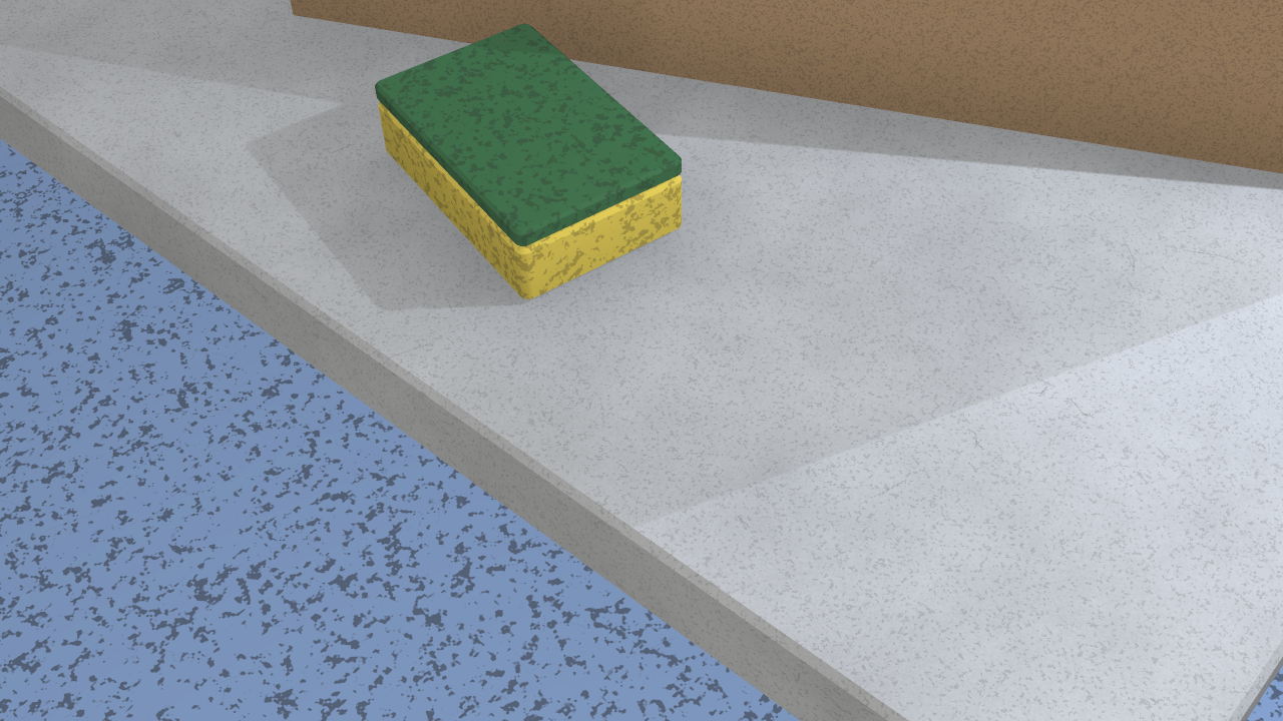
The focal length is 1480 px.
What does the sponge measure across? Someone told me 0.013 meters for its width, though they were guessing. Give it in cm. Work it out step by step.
Depth ~ 44.0 cm
Edge pixels: (453, 223), (601, 88)
Size in pixels = sqrt((601 - 453)**2 + (223 - 88)**2) = 200 px
Physical size = depth * size in pixels / focal length = 44.0 * 200 / 1480 = 5.9 cm
